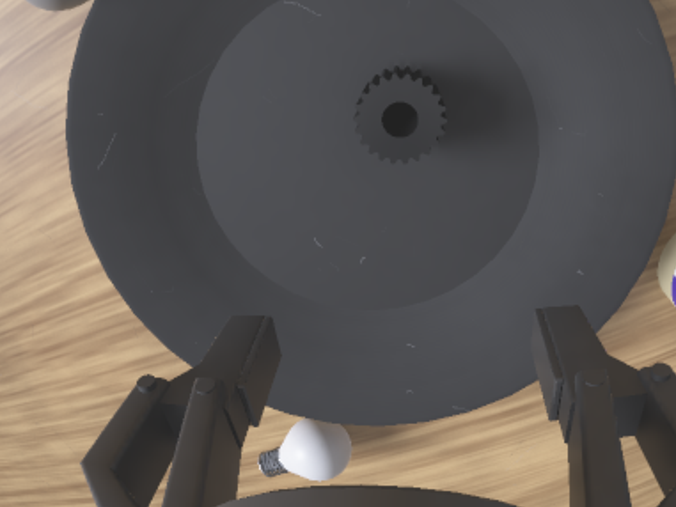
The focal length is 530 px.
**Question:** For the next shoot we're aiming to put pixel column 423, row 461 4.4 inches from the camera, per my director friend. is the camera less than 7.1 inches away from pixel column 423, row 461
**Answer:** no

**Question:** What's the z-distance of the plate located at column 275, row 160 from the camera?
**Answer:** 7.8 inches

